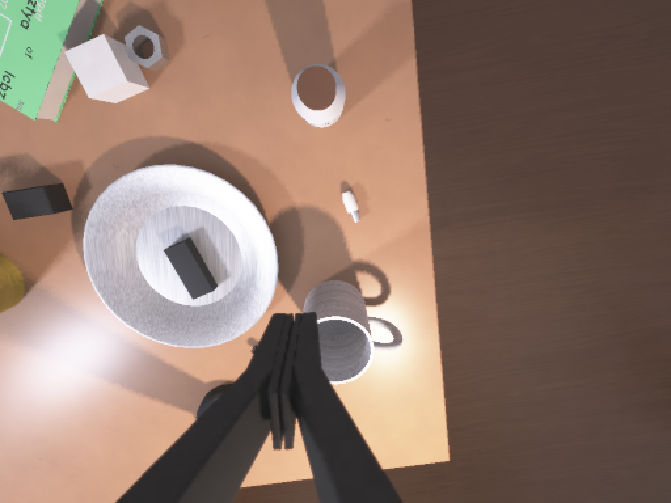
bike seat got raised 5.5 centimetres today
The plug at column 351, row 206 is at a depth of 37.5 centimetres.
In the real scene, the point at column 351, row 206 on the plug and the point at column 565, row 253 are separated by 99.3 centimetres, point to point.
